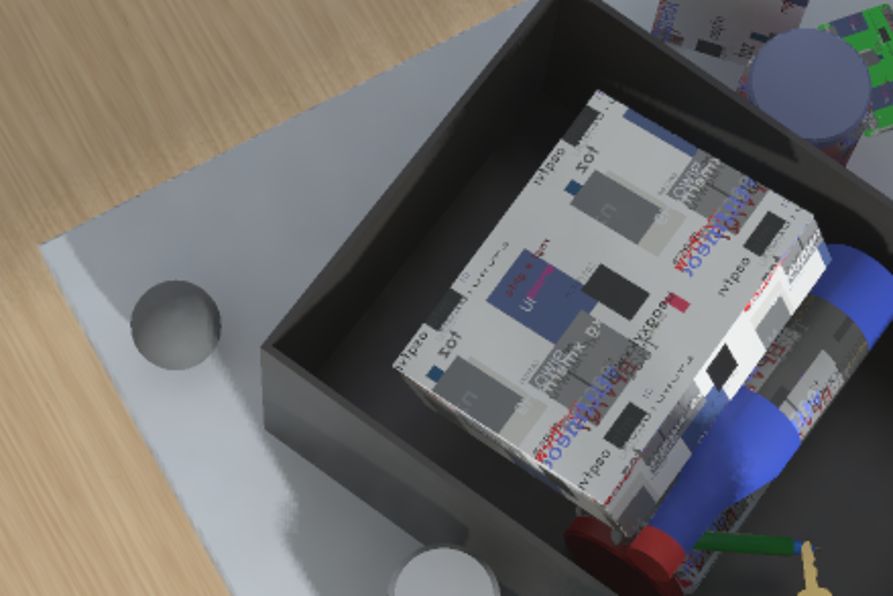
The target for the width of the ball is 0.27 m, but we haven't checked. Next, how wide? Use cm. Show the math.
Distance: about 176.5 cm
Endpoints: (144, 294), (206, 356)
Size in pixels = sqrt((206 - 144)^2 + (356 - 294)^2) = 88 px
Focal length: about 2840 px
Real size = distance * size in pixels / focal length = 176.5 * 88 / 2840 = 5.5 cm
